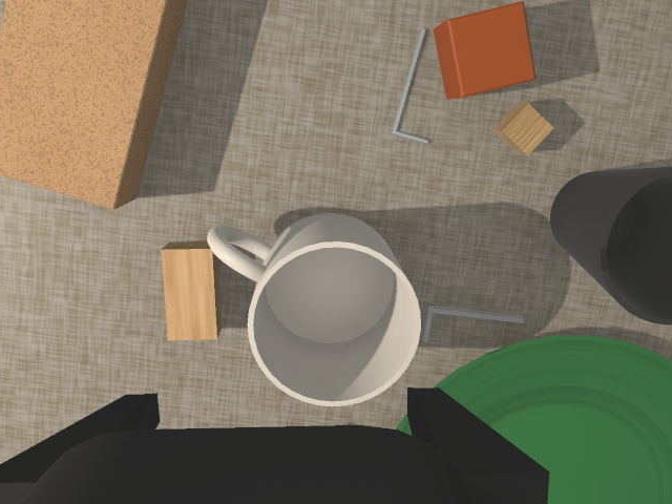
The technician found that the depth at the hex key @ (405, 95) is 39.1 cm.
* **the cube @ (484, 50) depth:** 34.8 cm
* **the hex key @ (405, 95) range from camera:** 39.1 cm
